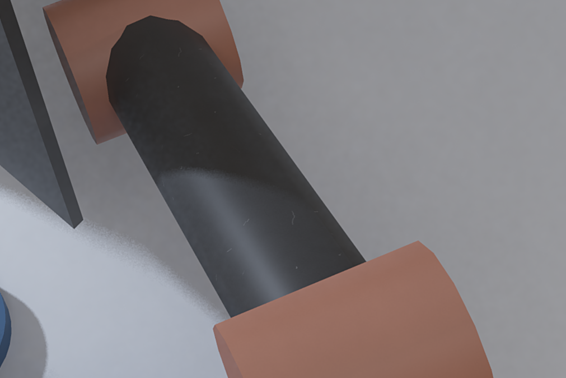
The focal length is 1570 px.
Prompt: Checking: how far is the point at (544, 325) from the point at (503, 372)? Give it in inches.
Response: Roughly 1.7in.

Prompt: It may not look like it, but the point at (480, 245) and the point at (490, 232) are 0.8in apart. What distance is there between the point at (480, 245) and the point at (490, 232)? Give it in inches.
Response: I get 0.8in.

